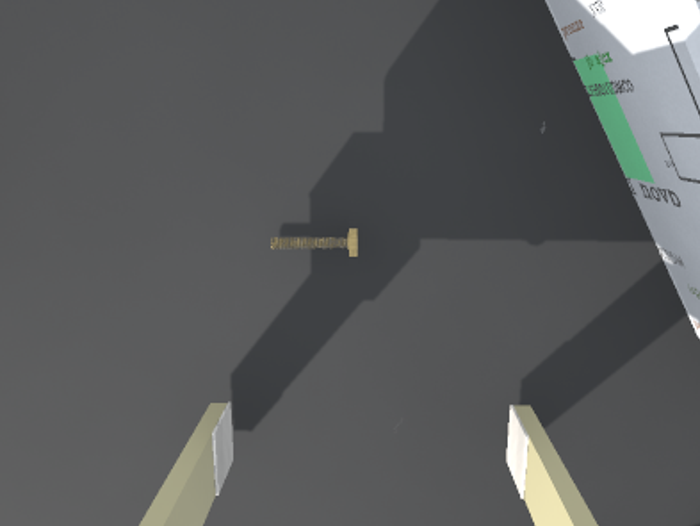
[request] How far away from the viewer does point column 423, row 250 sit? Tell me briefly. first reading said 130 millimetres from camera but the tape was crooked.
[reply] Close to 146 millimetres.
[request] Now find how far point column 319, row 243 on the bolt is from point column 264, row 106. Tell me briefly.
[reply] That's roughly 36 millimetres.
